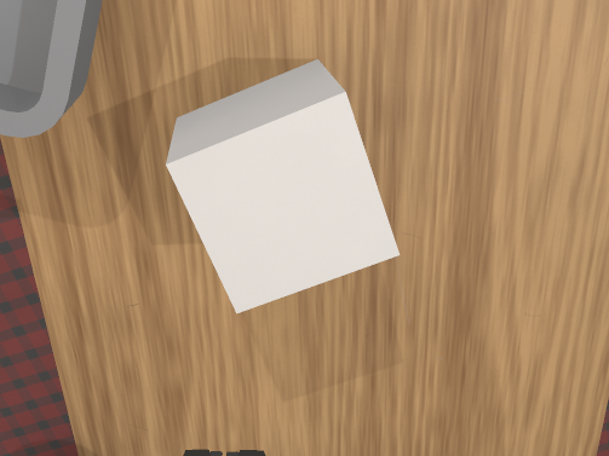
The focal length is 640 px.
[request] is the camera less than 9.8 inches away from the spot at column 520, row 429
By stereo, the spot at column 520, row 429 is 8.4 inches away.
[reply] yes
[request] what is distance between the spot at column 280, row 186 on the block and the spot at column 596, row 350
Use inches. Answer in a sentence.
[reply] It comes to 5 inches.
